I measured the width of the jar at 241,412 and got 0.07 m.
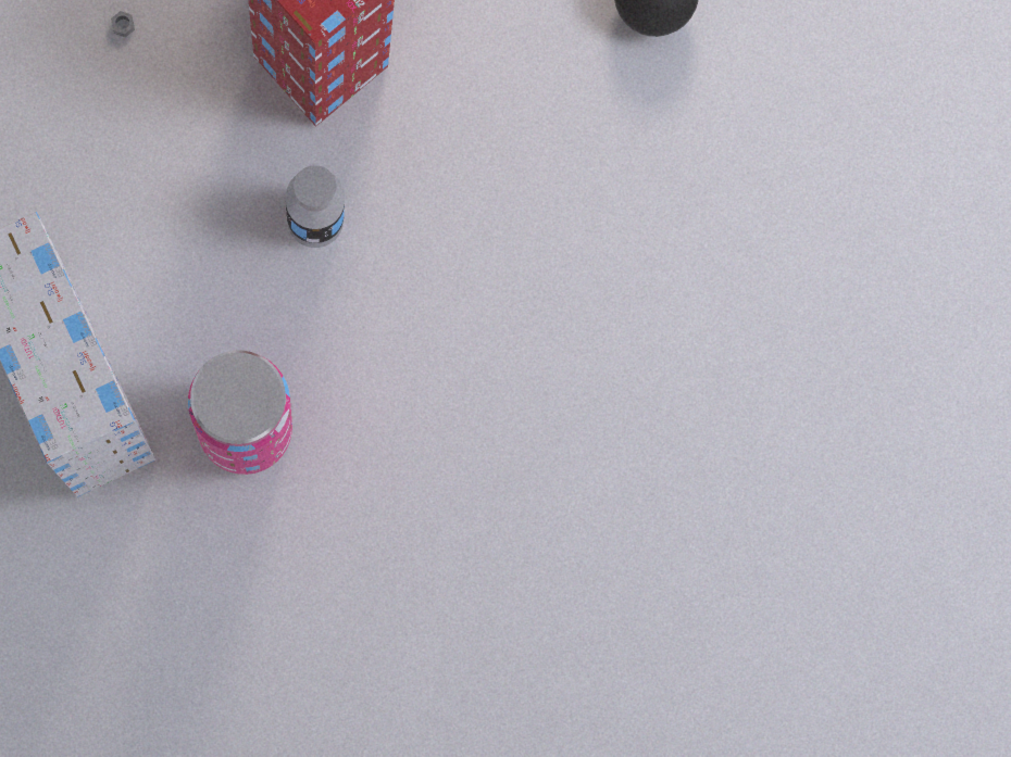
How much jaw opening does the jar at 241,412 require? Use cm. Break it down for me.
Physical span ~ 7.0 cm (from the question)
Answer: 7.0 cm
